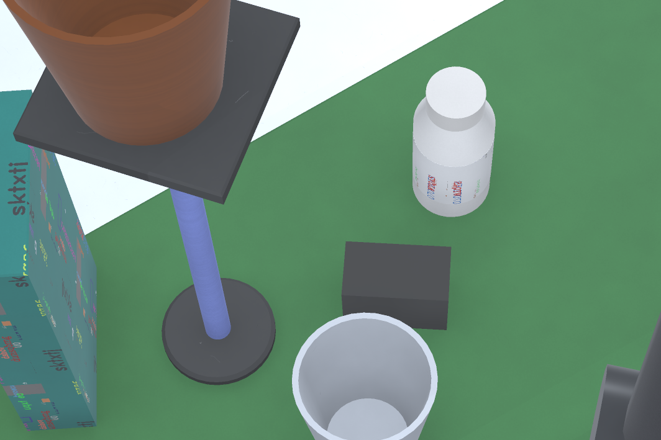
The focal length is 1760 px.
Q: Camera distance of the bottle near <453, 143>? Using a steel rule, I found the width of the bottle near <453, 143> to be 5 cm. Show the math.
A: Physical size ≈ 5.0 cm (as stated)
Opposite edges: (413, 139), (493, 144)
Size in the image = √((493 - 413)² + (144 - 139)²) = 80 px
Distance = focal length × physical size / size in the image = 1760 × 5.0 / 80 = 110.0 cm
